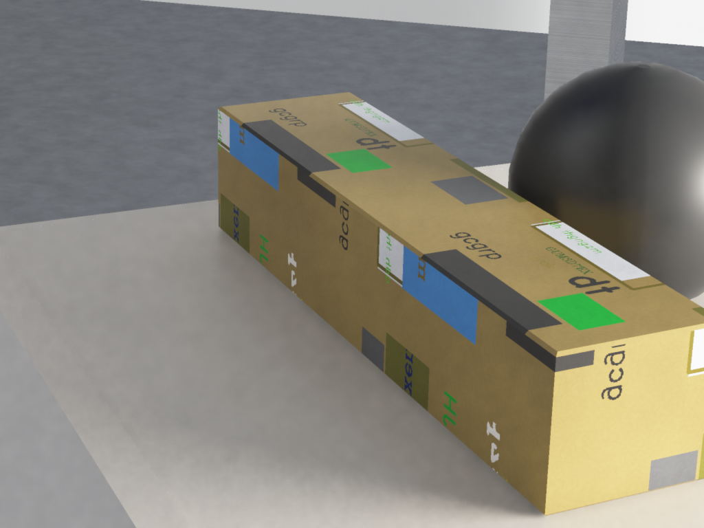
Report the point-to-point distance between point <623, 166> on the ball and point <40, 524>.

17.5 cm

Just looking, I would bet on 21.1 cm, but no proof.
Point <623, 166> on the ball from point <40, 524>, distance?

17.5 cm

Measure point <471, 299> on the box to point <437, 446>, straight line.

3.7 cm

